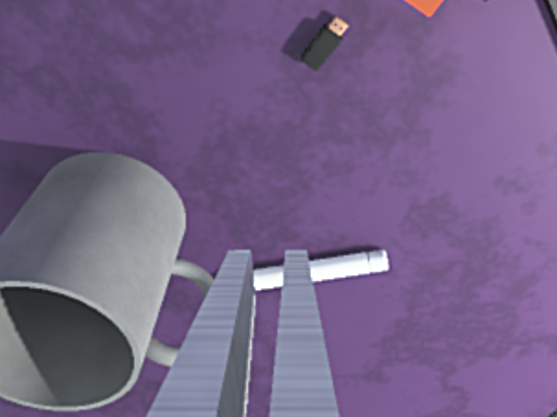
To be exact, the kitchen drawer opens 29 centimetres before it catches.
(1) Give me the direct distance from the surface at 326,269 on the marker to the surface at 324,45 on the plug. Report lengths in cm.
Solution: roughly 15.1 cm
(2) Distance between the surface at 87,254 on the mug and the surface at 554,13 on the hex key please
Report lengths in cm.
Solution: roughly 25.4 cm
